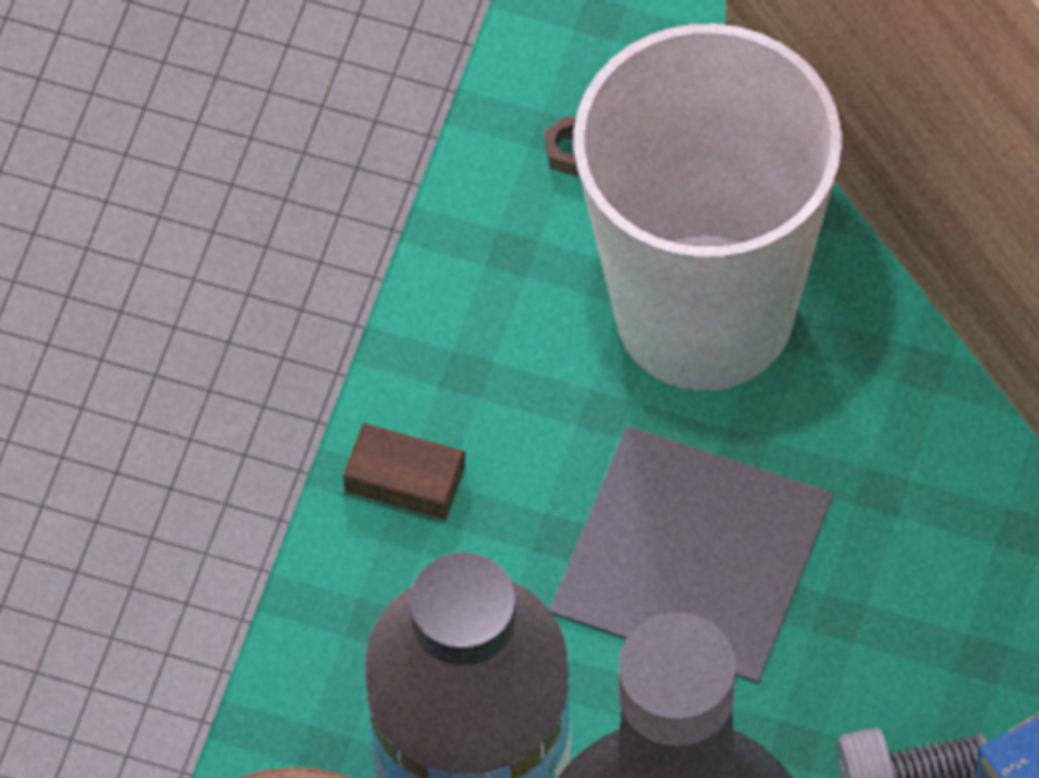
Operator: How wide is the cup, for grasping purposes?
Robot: Around 0.07 m
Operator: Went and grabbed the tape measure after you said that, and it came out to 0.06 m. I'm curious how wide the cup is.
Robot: 0.06 m
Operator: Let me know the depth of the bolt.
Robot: Around 1.53 m
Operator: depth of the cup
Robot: Around 1.59 m
